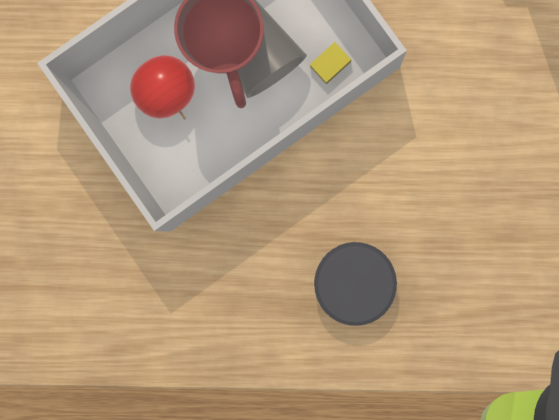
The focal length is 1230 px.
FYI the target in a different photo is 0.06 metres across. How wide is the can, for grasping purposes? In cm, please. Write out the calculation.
Depth ≈ 126.2 cm
Edge pixels: (314, 284), (396, 284)
Span in the image = 396 - 314 = 82 px
Real span = depth · span in the image / focal length = 126.2 · 82 / 1230 = 8.4 cm
